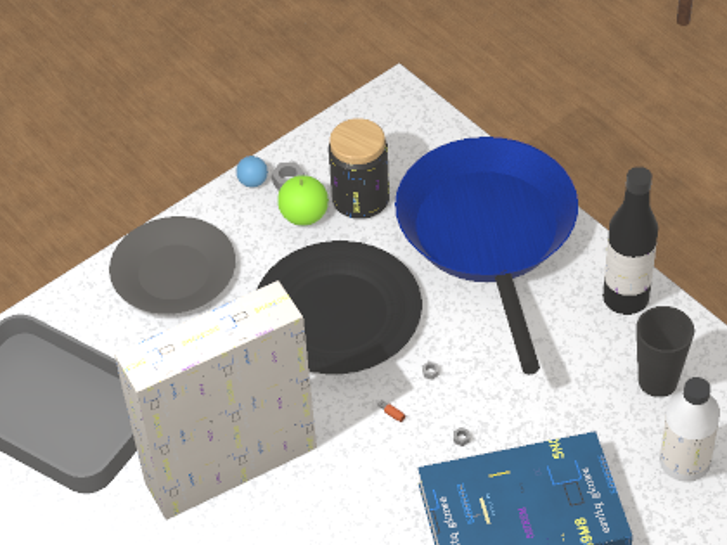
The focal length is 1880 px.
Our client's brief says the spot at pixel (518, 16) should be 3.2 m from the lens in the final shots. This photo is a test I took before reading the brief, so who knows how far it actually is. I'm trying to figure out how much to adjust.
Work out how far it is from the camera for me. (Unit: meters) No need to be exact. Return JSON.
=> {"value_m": 3.9}
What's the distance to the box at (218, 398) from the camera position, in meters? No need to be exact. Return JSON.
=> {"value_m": 2.1}
